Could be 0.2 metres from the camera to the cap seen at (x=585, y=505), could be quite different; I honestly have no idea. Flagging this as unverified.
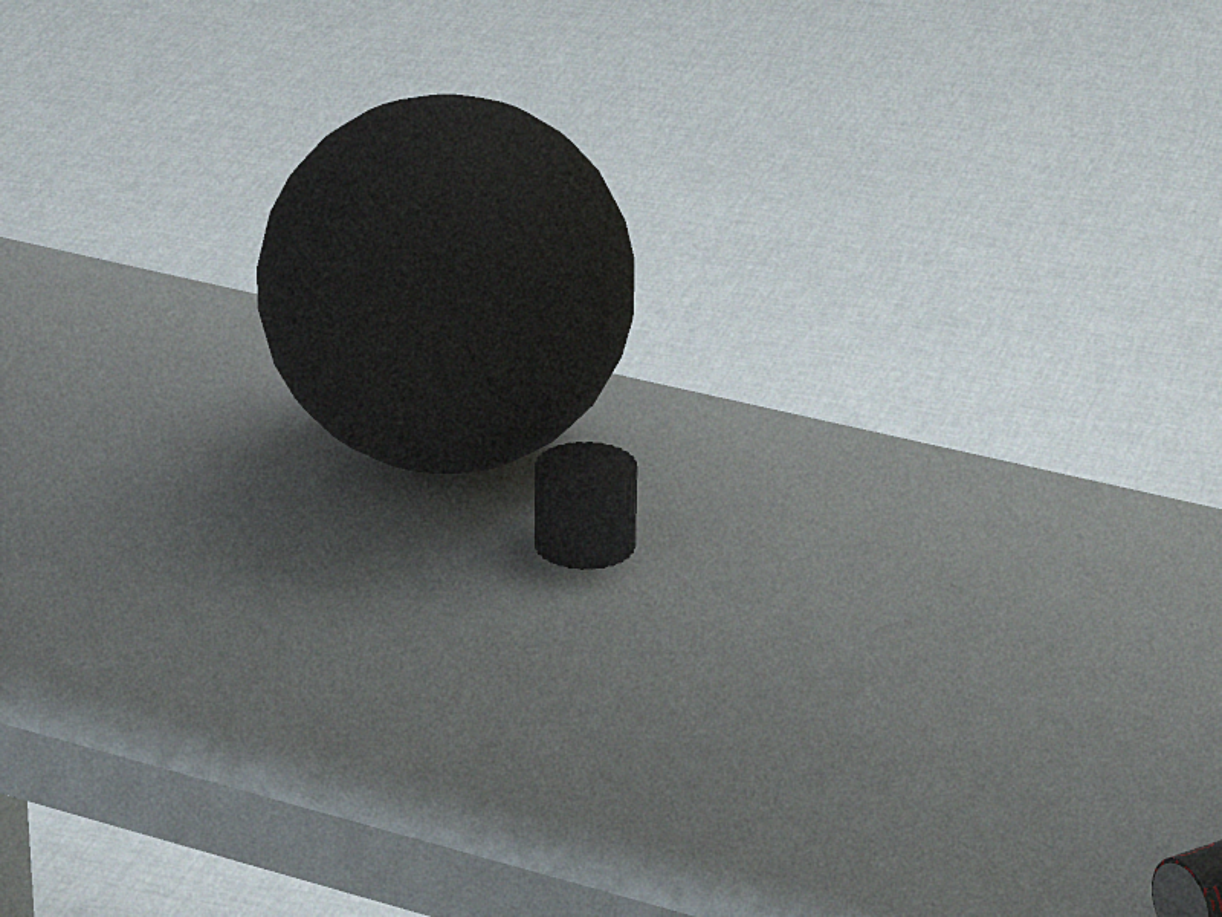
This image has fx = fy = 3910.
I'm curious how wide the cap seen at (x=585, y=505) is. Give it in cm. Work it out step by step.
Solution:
Depth ≈ 66.5 cm
Endpoints: (535, 505), (636, 505)
Apparent span = 636 − 535 = 101 px
True span = depth × apparent span ÷ focal length = 66.5 × 101 ÷ 3910 = 1.7 cm
